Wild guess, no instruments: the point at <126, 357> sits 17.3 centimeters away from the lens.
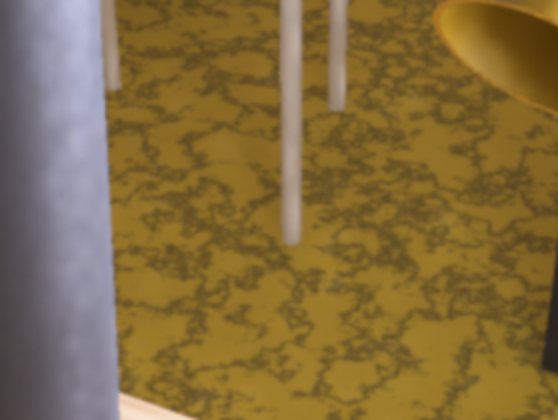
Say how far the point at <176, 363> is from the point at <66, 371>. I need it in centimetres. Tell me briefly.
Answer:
Estimated: 163.7 cm.
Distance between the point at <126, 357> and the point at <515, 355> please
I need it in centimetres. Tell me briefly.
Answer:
Roughly 50.4 cm.
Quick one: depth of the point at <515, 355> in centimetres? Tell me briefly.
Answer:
Depth: 190.8 cm.
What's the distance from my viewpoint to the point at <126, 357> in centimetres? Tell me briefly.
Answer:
190.9 cm or so.
